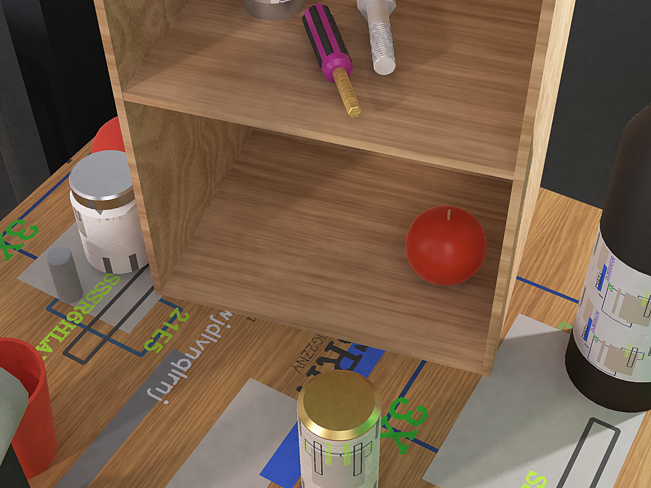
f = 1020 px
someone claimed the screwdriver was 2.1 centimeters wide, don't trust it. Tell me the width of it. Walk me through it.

Distance from the camera ≈ 70.9 cm
Edge pixels: (319, 67), (348, 55)
Size in pixels = √((348 − 319)² + (67 − 55)²) = 31 px
Real size = distance from the camera × size in pixels / focal length = 70.9 × 31 / 1020 = 2.2 cm
